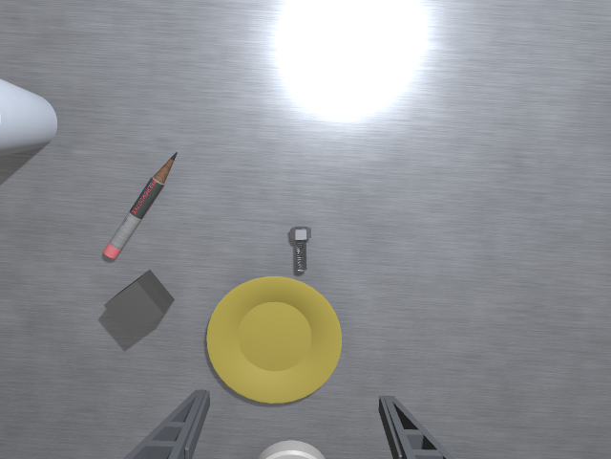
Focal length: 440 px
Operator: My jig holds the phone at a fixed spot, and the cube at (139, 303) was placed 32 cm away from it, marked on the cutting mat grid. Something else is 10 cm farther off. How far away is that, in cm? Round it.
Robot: 42 cm
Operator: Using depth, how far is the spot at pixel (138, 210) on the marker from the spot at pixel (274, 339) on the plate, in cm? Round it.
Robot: 15 cm
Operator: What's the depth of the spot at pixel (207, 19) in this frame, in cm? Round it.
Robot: 32 cm
